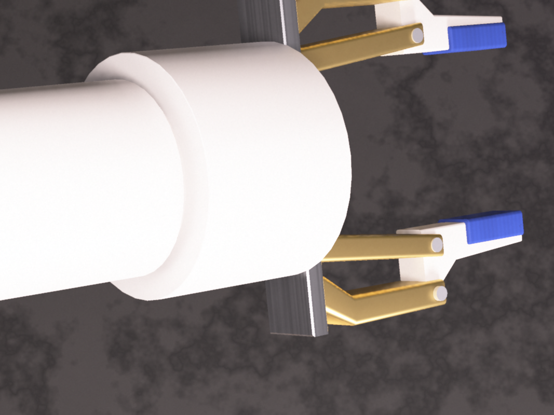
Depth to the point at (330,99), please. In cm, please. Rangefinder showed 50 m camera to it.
I think there's been a mix-up: it looks like 50 cm, not 50 m.

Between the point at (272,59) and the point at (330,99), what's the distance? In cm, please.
about 2 cm

